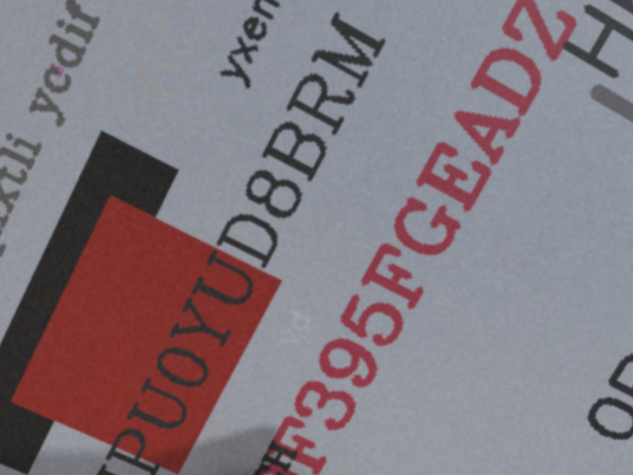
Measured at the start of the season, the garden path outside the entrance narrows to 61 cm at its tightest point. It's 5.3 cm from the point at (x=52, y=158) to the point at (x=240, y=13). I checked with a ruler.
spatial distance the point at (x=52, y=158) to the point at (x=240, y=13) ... 5.3 cm
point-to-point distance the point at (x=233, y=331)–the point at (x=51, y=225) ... 4.8 cm
